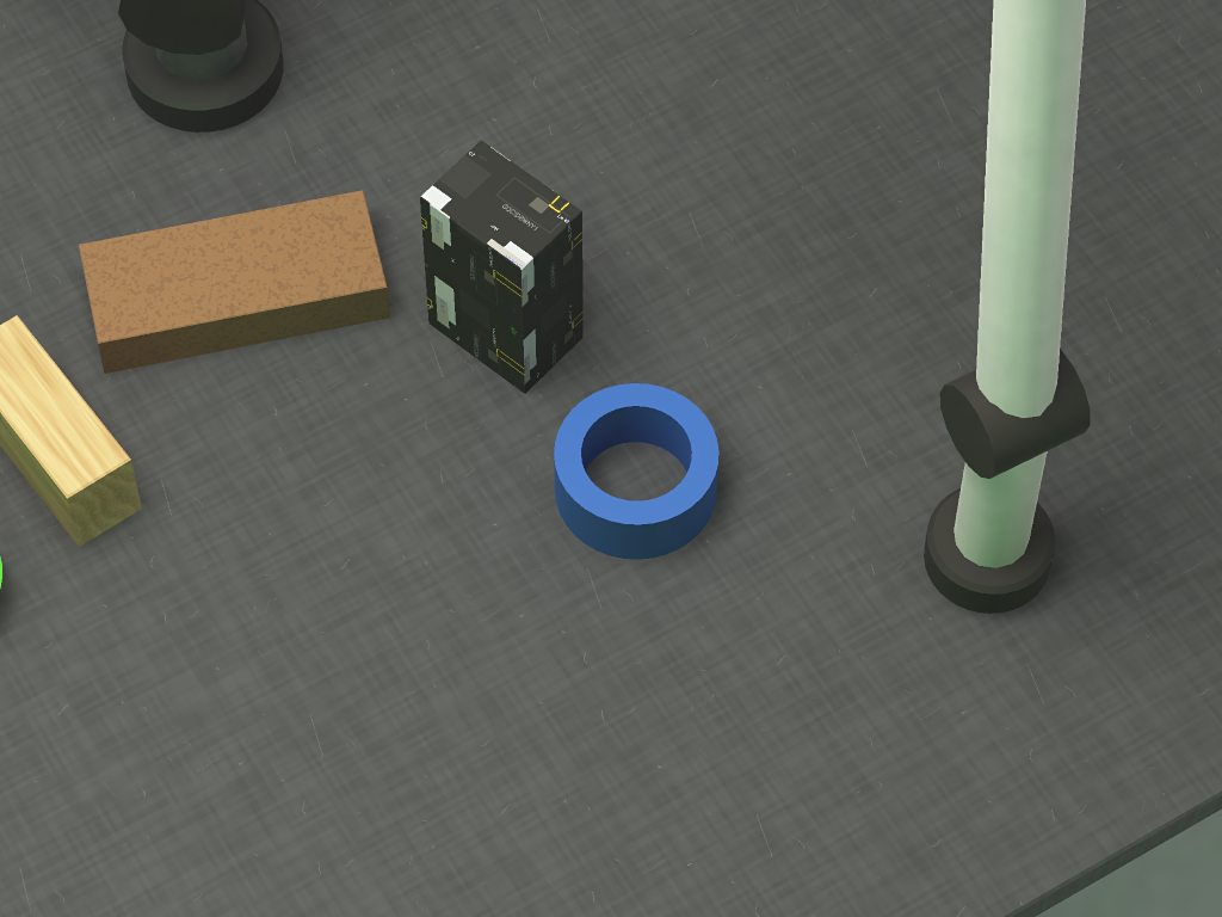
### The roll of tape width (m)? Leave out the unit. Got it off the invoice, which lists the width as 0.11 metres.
0.11

